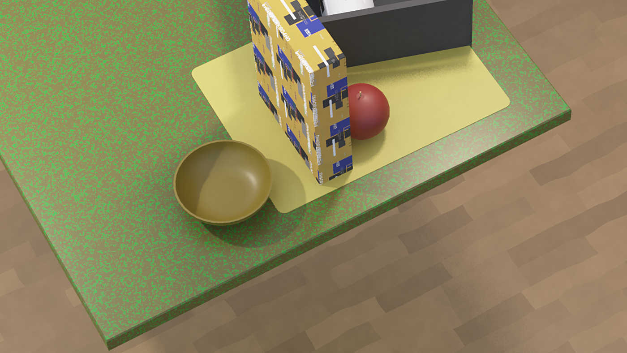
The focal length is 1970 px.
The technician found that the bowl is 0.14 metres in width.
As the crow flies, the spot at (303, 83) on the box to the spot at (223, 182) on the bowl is 0.25 metres.
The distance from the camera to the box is 2.63 metres.
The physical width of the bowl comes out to 0.14 metres.
